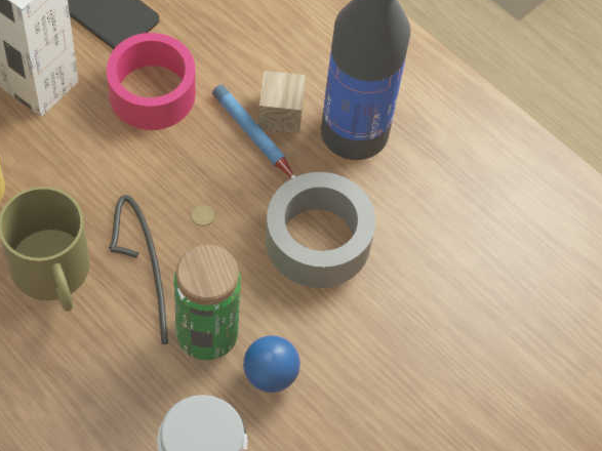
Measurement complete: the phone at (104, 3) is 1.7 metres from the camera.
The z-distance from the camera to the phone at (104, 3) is 1.7 metres.
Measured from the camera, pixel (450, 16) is 2.77 metres away.
